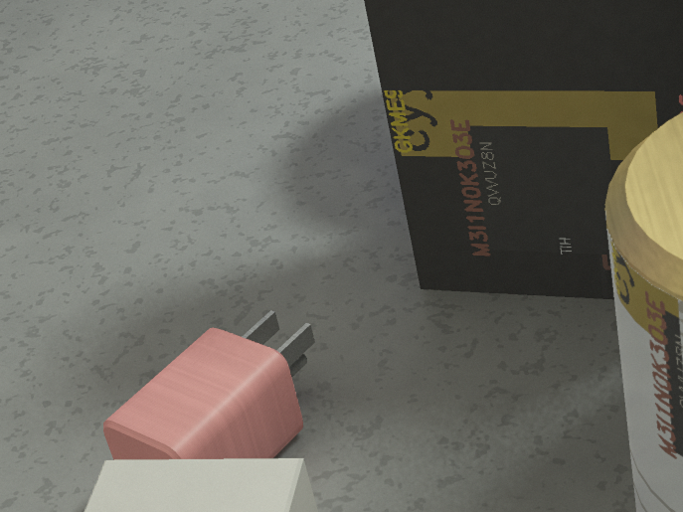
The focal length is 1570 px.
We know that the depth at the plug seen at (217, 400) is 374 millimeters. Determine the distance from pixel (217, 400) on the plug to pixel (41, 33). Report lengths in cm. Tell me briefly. Straight line: 28.9 centimetres.
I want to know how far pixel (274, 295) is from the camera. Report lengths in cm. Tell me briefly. The camera is 45.1 centimetres from pixel (274, 295).
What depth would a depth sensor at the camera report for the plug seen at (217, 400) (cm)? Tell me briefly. It's 37.4 centimetres away.
